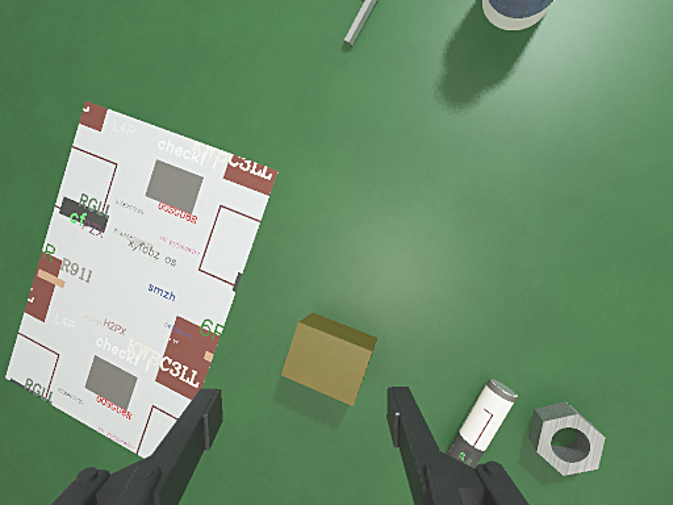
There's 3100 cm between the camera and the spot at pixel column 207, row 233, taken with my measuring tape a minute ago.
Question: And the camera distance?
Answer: About 32.7 cm, going by the photo. Is 3100 cm a typo?

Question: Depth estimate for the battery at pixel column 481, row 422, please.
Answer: about 26.2 cm

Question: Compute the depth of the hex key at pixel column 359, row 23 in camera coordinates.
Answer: about 28.6 cm

